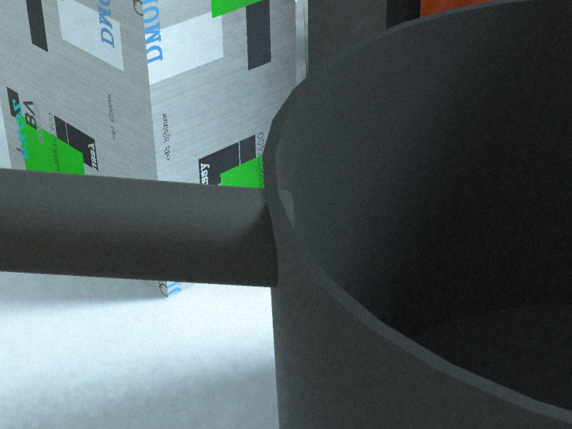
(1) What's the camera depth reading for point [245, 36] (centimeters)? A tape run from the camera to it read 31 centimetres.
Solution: 31 centimetres
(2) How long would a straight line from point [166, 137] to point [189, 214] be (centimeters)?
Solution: 11 centimetres
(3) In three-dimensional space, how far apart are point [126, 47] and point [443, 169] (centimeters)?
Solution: 8 centimetres
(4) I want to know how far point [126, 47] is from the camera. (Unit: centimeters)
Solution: 30 centimetres
